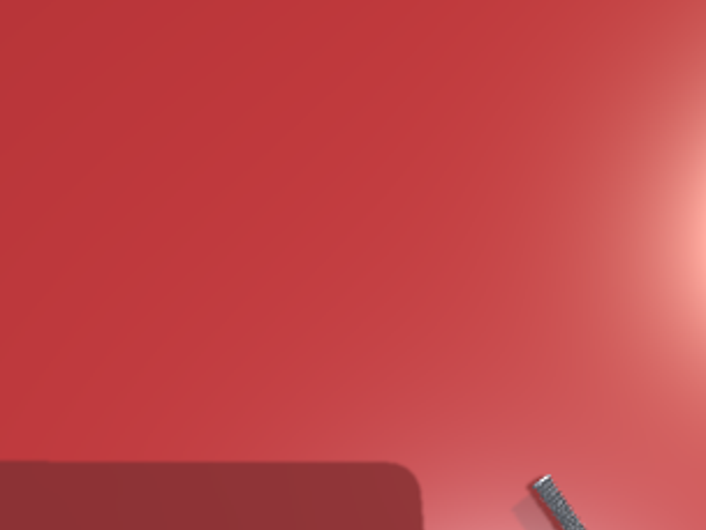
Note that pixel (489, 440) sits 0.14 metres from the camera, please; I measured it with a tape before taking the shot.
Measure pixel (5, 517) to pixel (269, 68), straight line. 0.089 metres
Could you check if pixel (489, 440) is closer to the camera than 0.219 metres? yes
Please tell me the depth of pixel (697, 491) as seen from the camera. 0.135 metres
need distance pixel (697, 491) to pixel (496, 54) 0.088 metres
